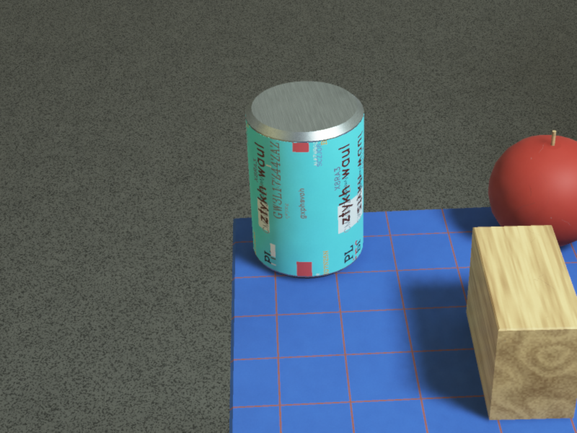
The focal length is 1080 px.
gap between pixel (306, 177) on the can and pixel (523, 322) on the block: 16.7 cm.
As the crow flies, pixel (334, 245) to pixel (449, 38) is 247.7 cm.
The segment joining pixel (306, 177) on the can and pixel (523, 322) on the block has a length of 16.7 cm.
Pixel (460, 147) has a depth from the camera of 258.3 cm.
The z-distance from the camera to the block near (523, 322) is 56.5 cm.
